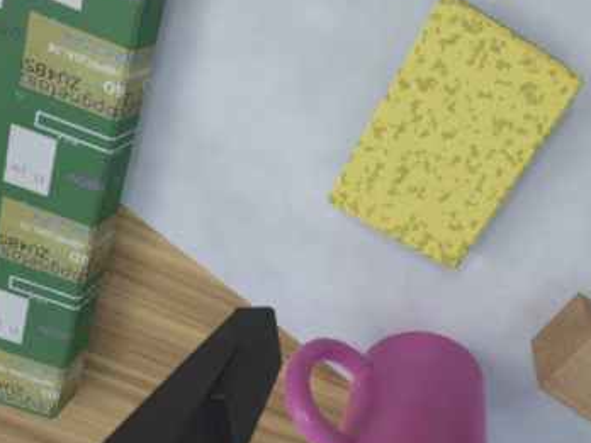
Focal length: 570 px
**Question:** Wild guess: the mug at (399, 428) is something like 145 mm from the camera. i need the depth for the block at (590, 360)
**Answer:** About 222 mm.

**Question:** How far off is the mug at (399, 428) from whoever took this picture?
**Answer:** About 224 mm.

